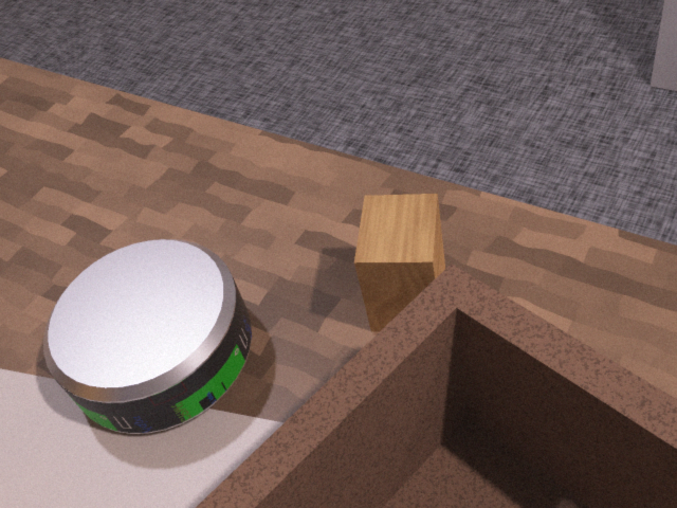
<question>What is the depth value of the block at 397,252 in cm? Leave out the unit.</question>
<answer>29.4</answer>
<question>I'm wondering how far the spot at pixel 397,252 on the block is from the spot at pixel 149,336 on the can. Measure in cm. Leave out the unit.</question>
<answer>10.7</answer>
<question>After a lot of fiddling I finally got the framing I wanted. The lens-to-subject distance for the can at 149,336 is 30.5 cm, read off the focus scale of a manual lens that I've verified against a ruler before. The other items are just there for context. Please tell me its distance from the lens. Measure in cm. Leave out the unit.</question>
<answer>30.5</answer>
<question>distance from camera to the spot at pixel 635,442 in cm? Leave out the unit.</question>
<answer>21.1</answer>
